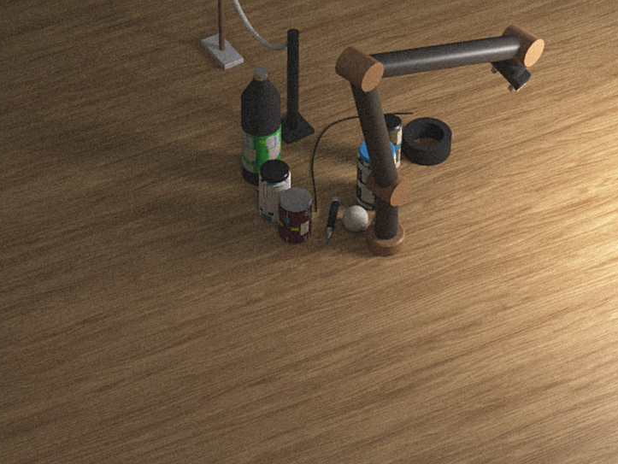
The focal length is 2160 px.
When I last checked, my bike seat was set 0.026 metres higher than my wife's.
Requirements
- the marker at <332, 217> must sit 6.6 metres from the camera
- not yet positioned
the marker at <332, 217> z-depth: 4.8 metres.
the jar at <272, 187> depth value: 4.73 metres.
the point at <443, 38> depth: 5.25 metres.
